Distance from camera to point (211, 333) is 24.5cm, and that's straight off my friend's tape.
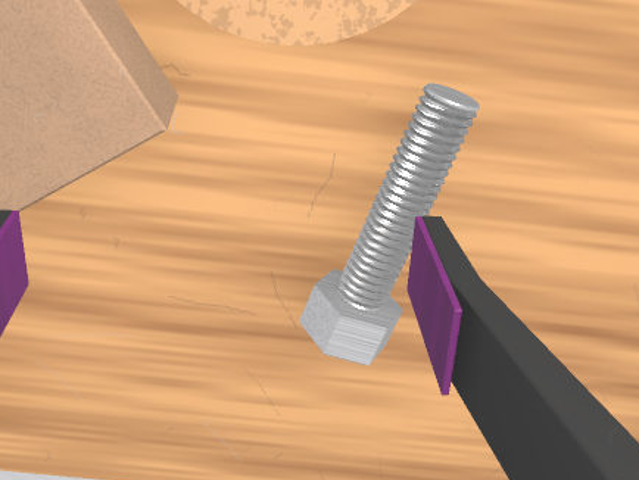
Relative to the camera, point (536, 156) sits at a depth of 22cm.
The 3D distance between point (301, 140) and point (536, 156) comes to 6.9cm.
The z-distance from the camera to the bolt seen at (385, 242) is 21cm.
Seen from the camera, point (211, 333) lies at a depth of 24.5cm.
